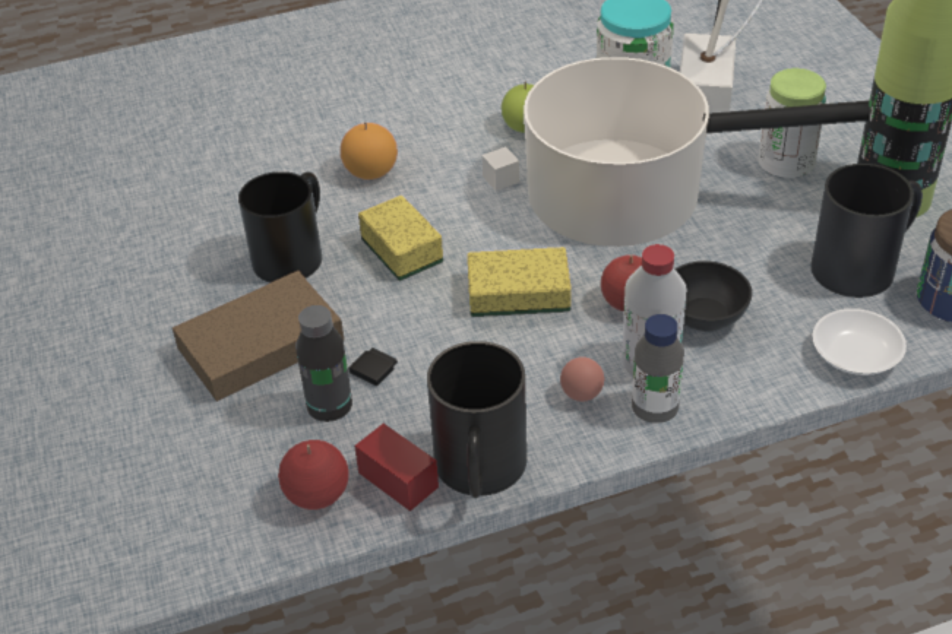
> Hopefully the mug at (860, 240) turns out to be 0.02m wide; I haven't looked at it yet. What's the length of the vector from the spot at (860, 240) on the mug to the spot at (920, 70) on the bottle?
Somewhere around 0.18m.
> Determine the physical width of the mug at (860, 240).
0.08m
